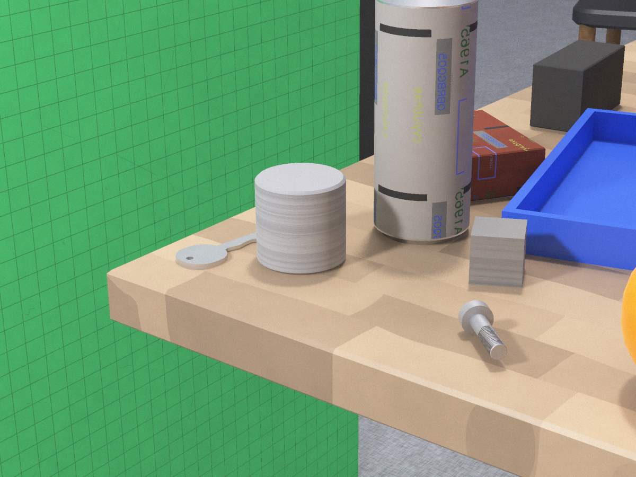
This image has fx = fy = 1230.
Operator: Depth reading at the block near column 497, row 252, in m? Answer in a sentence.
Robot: It's roughly 0.605 m from the lens.
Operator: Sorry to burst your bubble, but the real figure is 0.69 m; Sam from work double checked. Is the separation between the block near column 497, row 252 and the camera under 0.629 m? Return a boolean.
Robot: false
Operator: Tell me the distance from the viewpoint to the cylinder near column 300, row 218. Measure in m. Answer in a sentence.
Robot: The depth is 0.7 m.
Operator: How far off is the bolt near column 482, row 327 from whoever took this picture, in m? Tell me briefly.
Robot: 0.623 m from the camera.
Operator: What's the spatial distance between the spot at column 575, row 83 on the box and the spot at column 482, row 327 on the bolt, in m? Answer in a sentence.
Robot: It comes to 0.382 m.
